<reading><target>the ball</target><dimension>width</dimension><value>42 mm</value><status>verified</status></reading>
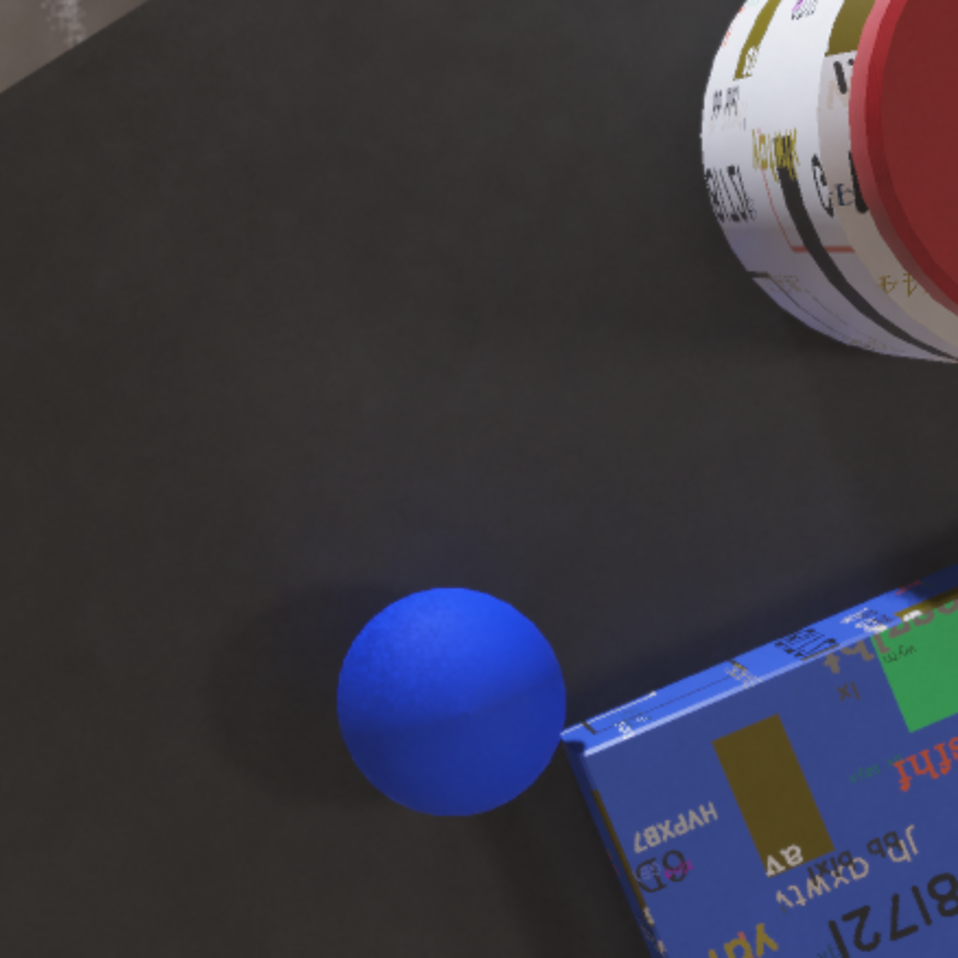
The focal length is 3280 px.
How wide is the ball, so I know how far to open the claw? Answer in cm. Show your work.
True size ≈ 4.2 cm, as given
Answer: 4.2 cm
